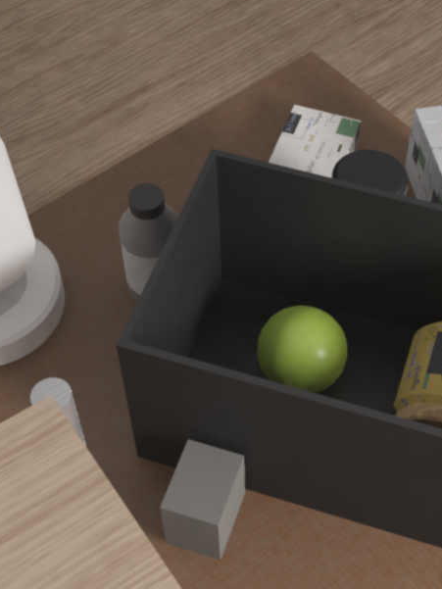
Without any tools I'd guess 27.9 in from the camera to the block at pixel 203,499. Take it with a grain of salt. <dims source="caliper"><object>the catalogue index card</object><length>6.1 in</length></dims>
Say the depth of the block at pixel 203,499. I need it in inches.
31.5
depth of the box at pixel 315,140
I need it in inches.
42
